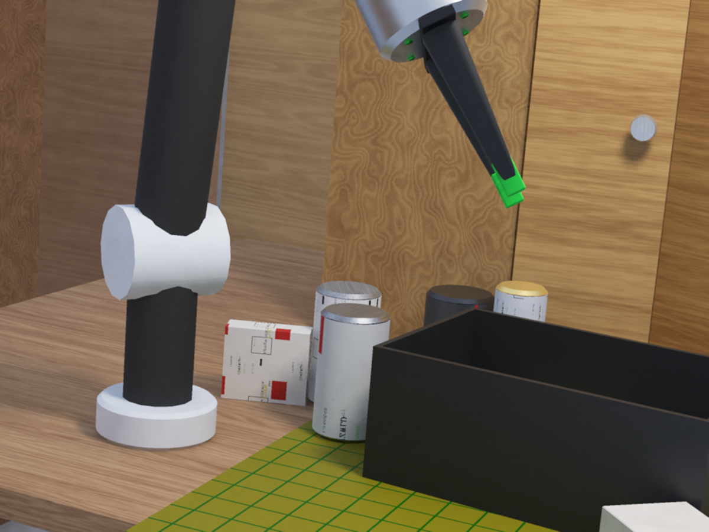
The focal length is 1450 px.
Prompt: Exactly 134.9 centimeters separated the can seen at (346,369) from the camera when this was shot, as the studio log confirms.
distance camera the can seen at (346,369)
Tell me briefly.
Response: That's 134.9 centimeters.

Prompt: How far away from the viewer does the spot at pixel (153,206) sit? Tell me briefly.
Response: That's 127.8 centimeters.

